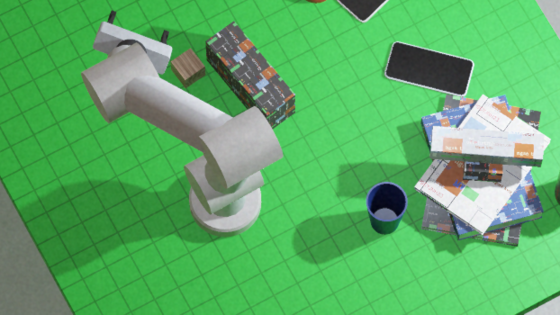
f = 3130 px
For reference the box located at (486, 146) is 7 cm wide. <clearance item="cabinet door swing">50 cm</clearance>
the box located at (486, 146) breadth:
7 cm
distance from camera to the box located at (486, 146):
695 cm
